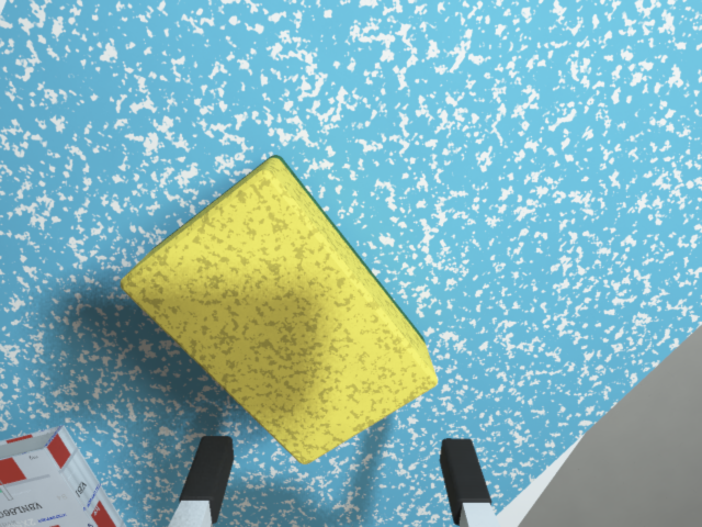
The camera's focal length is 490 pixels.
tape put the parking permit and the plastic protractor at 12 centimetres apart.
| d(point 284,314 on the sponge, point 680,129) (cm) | 18 |
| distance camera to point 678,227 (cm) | 21.9 |
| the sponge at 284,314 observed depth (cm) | 18.8 |
